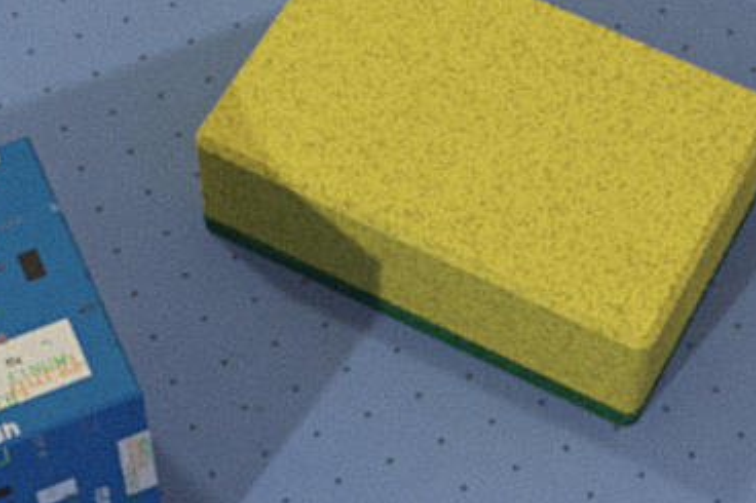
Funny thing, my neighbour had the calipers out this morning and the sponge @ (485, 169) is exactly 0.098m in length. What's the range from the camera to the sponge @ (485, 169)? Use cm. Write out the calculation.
Real size = 9.8 cm (your figure)
Opposite edges: (253, 53), (716, 272)
Apparent size = √((716 - 253)² + (272 - 53)²) = 512 px
Focal length ≈ 2480 px
Distance from the camera = focal length · real size / apparent size = 2480 · 9.8 / 512 = 47.5 cm
